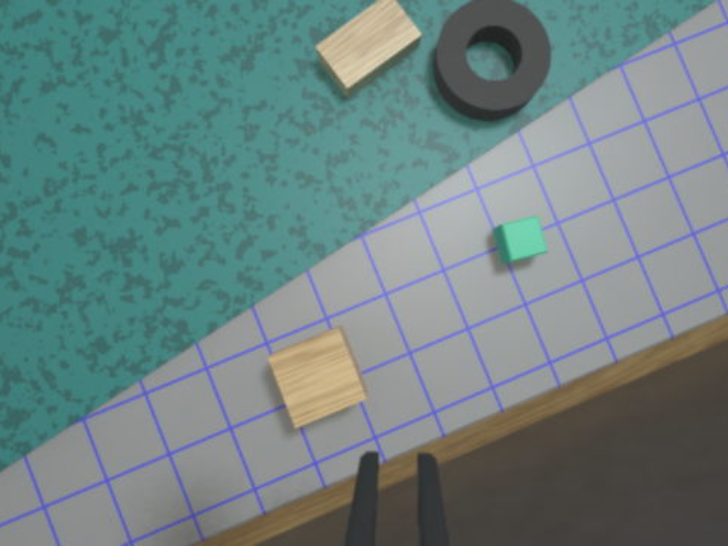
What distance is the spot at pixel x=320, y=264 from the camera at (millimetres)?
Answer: 315 mm
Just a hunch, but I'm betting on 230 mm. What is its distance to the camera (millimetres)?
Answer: 315 mm
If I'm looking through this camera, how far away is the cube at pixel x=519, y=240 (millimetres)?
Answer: 293 mm
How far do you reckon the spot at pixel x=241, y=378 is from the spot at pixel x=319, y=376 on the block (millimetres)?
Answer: 62 mm
